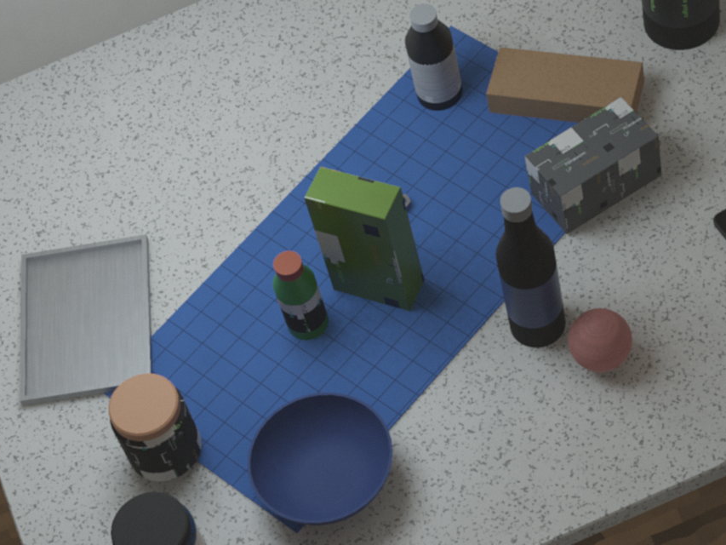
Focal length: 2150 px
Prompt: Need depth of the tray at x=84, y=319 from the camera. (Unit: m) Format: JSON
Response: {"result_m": 2.39}

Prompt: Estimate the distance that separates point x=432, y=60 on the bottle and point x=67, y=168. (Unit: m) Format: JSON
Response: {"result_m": 0.46}

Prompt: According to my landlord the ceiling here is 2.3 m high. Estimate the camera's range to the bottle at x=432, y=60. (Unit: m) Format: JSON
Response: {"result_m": 2.39}

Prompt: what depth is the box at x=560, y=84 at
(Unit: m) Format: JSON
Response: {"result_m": 2.42}

